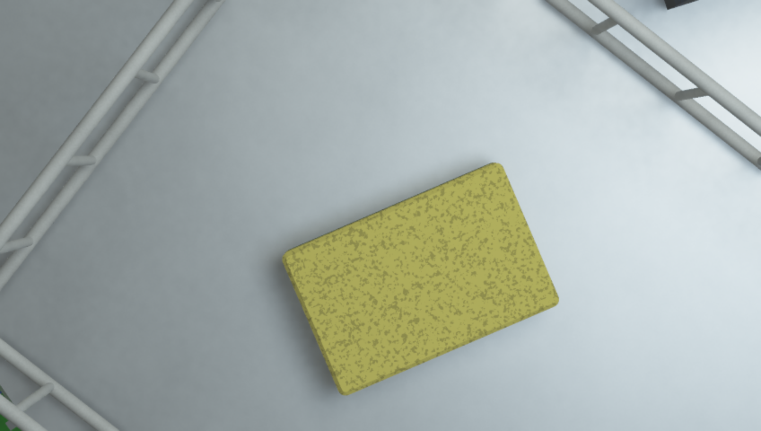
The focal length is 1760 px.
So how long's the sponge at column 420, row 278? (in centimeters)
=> The overall length of the sponge at column 420, row 278 works out to 11.1 centimetres.
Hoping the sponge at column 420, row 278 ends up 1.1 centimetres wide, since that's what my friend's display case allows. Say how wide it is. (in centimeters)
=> For the sponge at column 420, row 278, the width is 7.3 centimetres.
